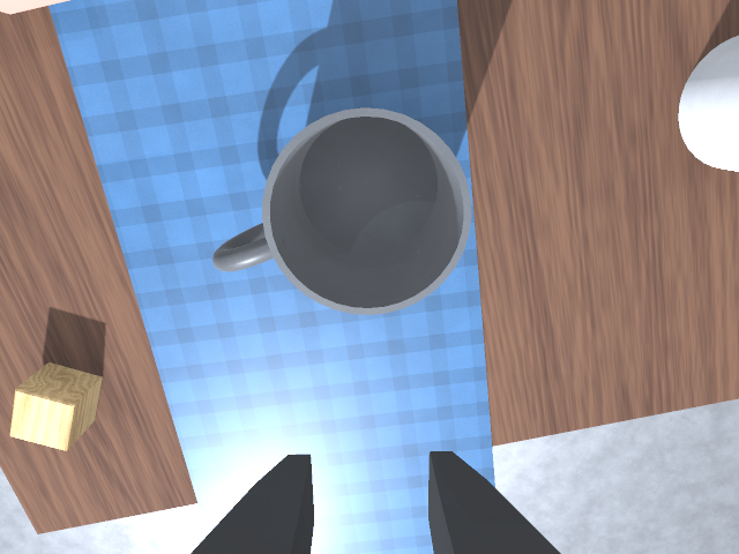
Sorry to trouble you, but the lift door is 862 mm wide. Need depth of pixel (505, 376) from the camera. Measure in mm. About 318 mm.
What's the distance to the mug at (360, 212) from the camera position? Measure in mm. About 282 mm.
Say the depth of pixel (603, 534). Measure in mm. About 1516 mm.
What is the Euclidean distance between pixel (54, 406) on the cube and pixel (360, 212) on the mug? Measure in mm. About 205 mm.
